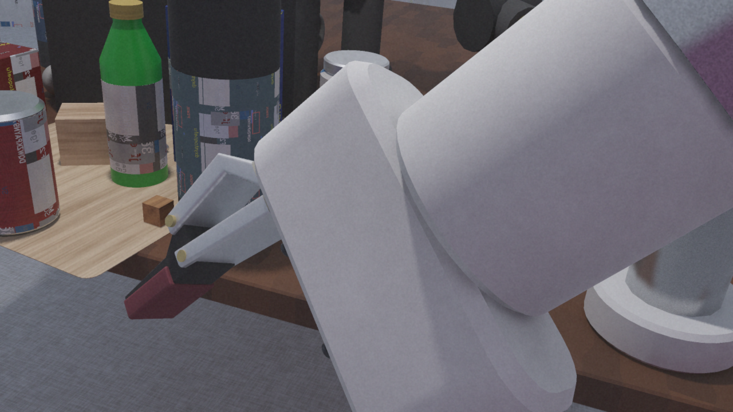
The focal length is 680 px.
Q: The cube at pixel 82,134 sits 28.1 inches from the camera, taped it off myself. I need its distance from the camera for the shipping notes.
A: 28.1 inches
